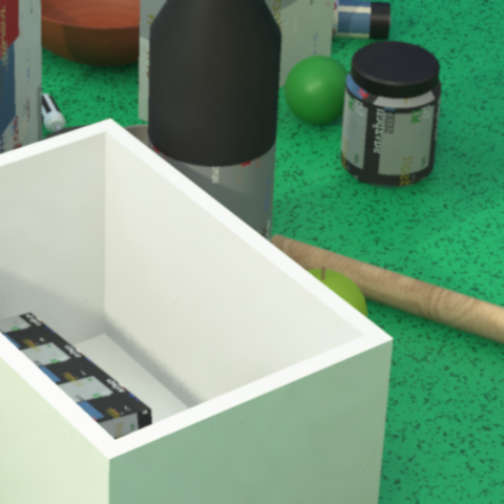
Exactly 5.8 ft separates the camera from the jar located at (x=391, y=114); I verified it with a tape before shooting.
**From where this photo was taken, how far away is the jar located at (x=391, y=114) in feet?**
5.8 ft

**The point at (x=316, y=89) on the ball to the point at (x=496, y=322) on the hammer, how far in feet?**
1 ft

